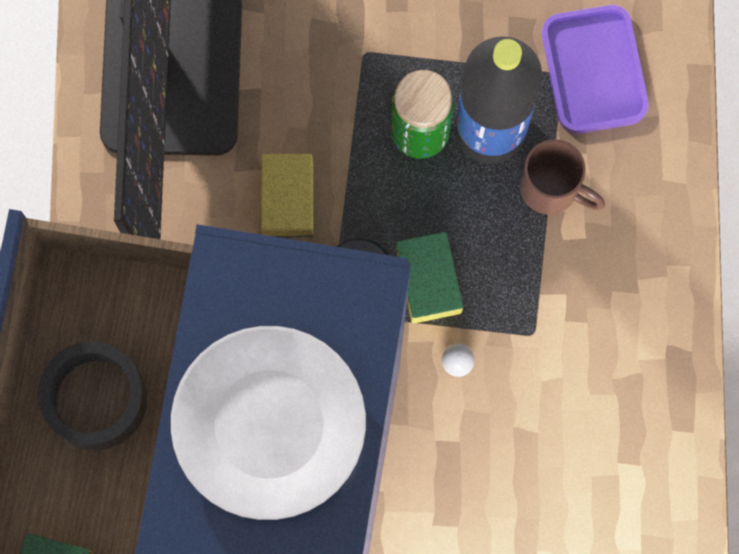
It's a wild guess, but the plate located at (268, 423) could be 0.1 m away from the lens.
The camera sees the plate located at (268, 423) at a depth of 1.8 m.
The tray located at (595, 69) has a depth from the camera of 2.5 m.
